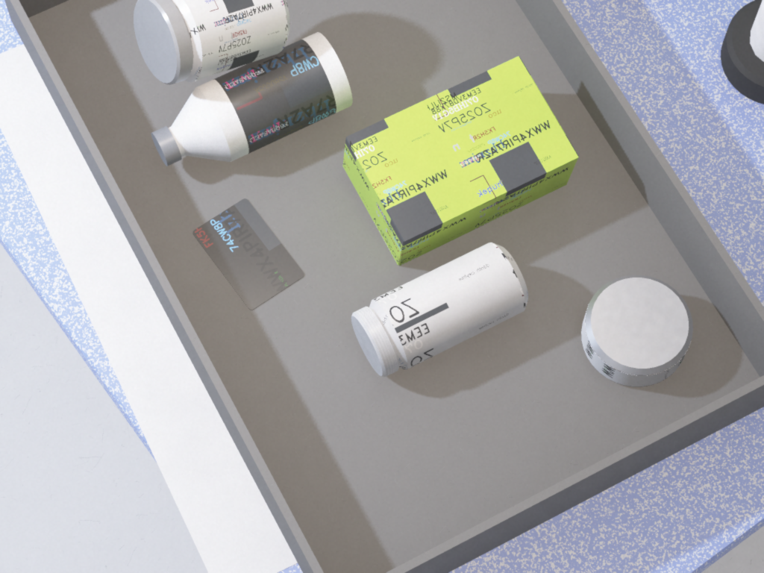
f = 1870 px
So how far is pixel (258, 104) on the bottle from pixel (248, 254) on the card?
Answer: 0.12 metres
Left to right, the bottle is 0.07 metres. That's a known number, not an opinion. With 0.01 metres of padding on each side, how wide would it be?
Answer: 0.09 metres
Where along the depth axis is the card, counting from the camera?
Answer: 1.62 metres
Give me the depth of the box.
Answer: 1.58 metres
